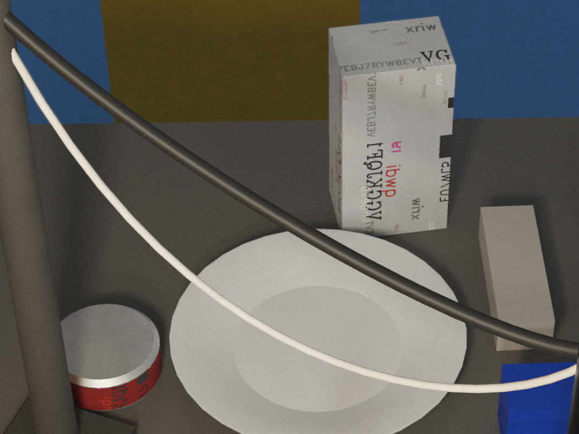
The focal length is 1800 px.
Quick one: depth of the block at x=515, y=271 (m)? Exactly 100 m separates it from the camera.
I think there's been a mix-up: it looks like 1.409 m, not 100 m.
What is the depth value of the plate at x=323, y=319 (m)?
Approximately 1.414 m.
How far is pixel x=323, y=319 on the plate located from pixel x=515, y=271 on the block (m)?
Somewhere around 0.155 m.
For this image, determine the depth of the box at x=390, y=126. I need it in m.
The camera is 1.403 m from the box at x=390, y=126.
